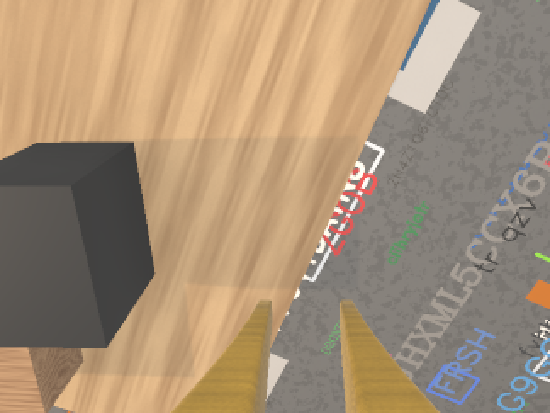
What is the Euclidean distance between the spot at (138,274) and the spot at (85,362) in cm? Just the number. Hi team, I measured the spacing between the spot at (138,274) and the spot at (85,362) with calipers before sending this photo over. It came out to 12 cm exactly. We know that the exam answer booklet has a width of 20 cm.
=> 12
